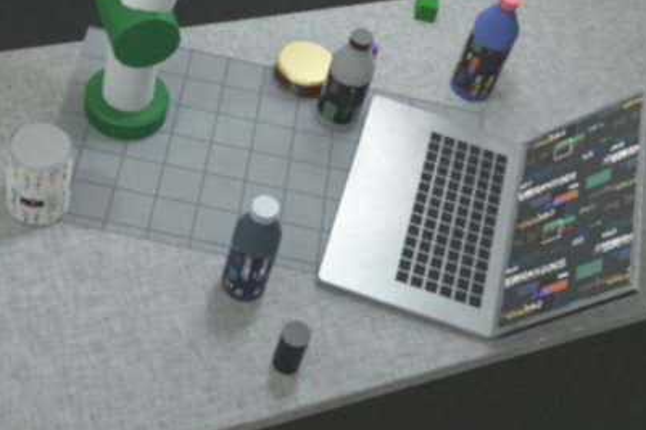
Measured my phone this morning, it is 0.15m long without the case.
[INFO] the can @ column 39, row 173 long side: 0.12m.
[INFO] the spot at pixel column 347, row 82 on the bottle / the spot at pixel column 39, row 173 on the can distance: 0.42m.
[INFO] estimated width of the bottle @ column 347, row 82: 0.06m.
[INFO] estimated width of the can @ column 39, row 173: 0.07m.
